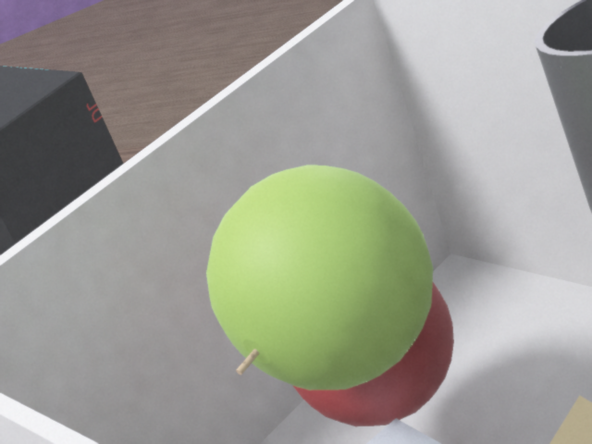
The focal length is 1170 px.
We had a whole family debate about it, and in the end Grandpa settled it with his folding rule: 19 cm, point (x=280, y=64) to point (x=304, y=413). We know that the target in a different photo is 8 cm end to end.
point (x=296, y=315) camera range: 42 cm.
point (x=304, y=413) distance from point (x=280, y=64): 19 cm.
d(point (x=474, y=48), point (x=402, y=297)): 22 cm.
